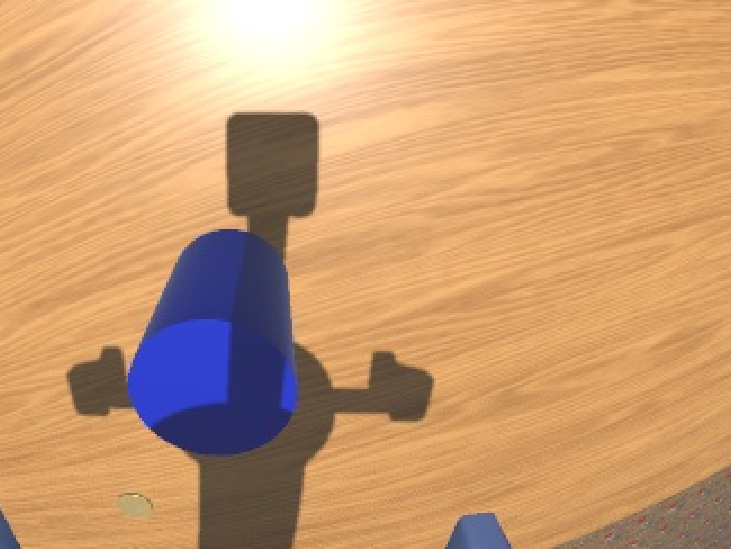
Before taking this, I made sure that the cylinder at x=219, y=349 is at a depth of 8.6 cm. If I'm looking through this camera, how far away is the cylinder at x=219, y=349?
8.6 cm
